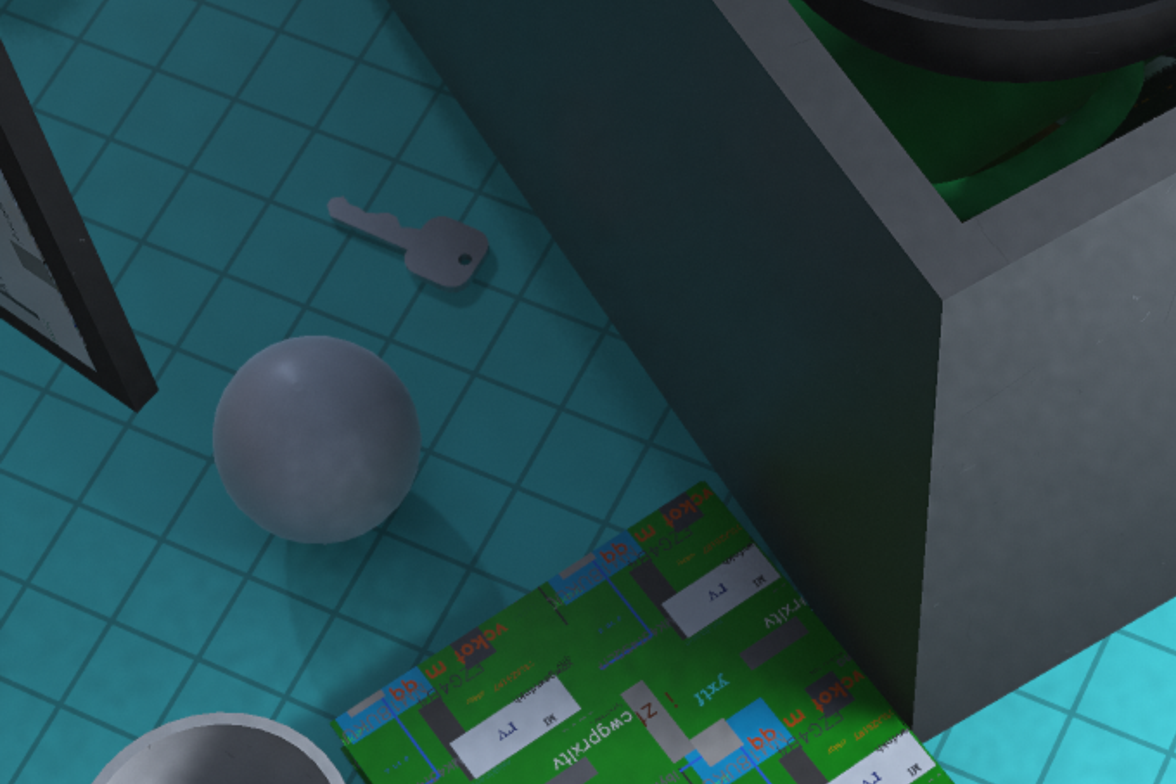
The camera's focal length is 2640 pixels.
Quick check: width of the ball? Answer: 55 mm, roughly.
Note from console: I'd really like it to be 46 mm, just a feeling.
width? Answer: Probably around 55 mm.
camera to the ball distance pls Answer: Roughly 696 mm.
